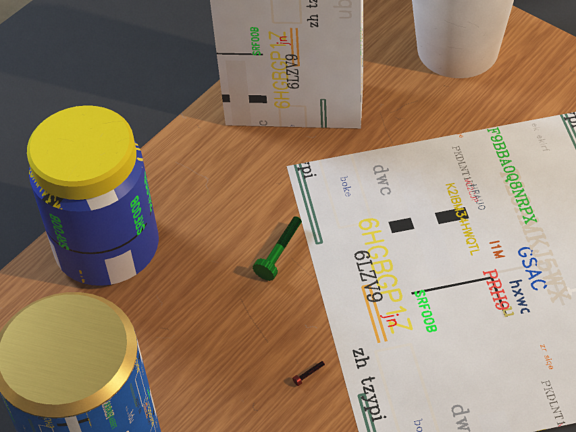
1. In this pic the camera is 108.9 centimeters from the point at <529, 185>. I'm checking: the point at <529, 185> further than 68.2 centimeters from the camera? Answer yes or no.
yes
